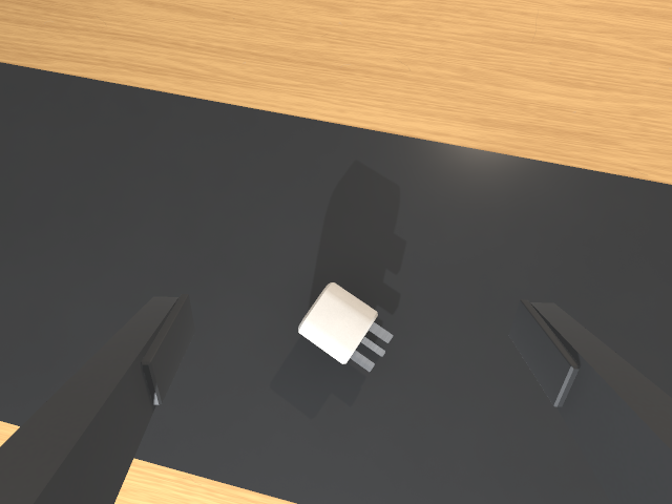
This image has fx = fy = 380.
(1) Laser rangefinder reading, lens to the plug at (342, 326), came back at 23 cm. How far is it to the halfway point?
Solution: 11.5 cm.
